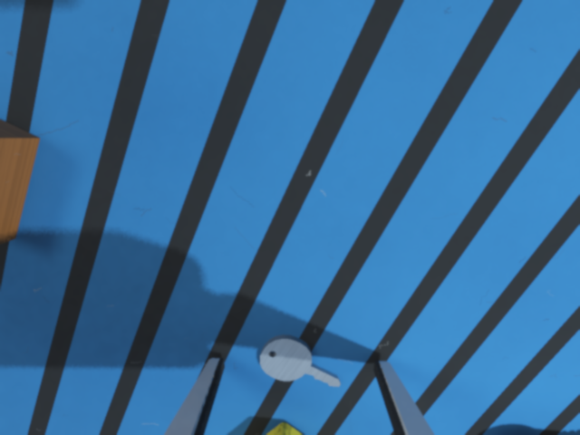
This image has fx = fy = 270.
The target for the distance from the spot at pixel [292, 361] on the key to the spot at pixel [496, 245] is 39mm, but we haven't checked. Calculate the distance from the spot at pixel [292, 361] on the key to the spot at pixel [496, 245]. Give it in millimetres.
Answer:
Around 114mm, point to point.
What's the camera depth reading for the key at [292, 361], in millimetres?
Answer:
Roughly 142mm.
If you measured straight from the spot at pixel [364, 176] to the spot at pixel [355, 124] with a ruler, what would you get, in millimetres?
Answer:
The distance is about 22mm.
